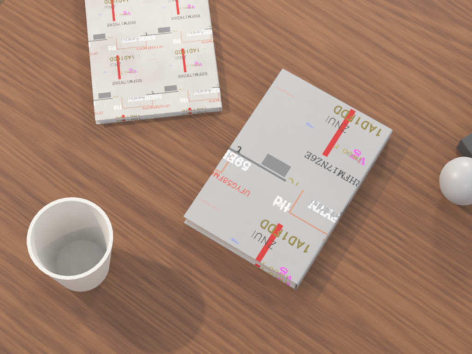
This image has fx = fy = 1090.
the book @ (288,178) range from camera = 41.5 inches
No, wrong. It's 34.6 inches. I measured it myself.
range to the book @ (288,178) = 34.6 inches
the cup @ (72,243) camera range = 34.3 inches
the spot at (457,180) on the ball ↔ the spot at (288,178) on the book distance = 5.3 inches
